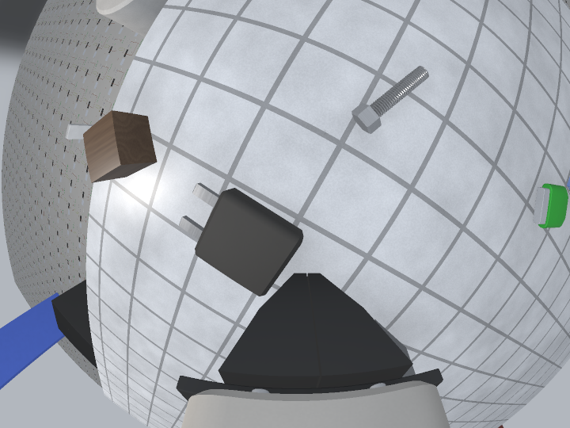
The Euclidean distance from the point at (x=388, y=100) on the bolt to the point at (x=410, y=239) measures 7.5cm.
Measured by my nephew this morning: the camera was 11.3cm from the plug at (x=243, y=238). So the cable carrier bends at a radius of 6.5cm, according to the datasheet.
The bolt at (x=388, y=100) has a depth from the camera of 9.4cm.
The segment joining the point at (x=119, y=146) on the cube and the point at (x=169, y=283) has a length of 10cm.
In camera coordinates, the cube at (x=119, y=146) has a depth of 9.7cm.
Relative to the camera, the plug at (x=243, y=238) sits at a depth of 11.3cm.
